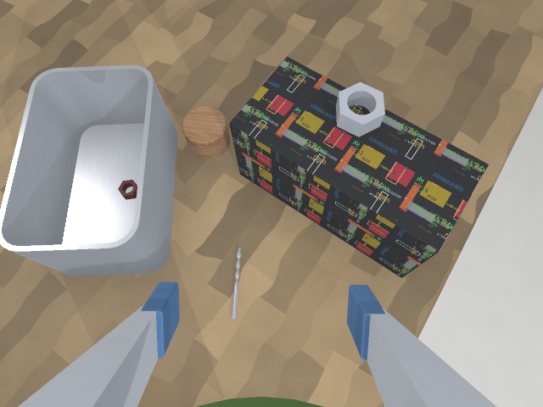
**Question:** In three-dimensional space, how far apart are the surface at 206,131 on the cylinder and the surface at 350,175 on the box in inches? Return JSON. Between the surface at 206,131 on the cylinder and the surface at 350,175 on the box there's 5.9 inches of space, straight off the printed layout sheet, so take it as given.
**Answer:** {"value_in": 5.9}

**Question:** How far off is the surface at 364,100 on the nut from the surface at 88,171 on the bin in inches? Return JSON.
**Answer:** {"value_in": 10.5}

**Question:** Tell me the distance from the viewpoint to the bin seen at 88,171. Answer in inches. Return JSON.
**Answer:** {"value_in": 15.1}

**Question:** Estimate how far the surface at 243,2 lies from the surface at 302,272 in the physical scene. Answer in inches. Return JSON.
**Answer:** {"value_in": 12.9}

